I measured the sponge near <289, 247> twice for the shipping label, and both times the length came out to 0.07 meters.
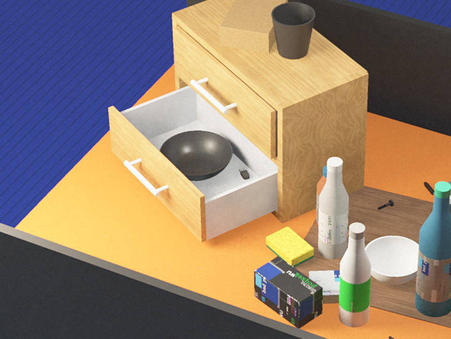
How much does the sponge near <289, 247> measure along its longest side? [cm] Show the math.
True span ≈ 7.0 cm (from the question)
No estimate is needed, so the answer is 7.0 cm.
